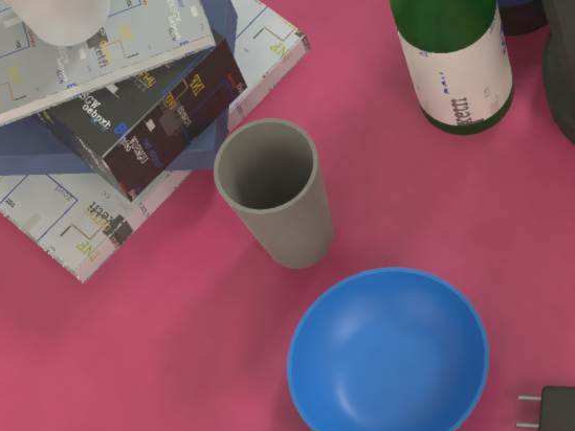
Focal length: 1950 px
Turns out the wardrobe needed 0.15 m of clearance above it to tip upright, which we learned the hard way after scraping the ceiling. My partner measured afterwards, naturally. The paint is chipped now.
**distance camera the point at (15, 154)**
About 1.38 m.

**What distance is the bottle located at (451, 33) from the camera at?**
About 1.25 m.

